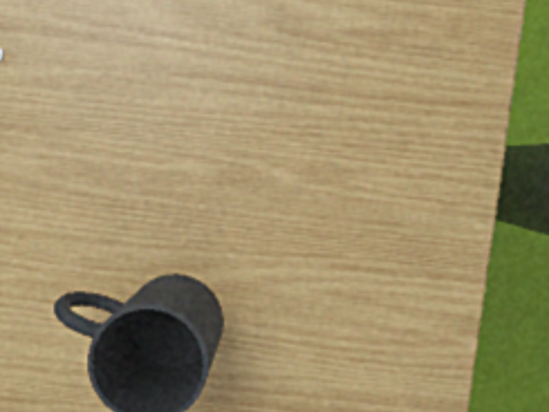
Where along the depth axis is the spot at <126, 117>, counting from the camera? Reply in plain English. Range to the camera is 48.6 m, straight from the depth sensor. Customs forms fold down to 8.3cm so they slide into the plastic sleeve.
Roughly 48.6cm. The 48.6 m figure must have the wrong number or unit.
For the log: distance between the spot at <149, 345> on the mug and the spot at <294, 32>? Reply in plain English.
roughly 24.5cm
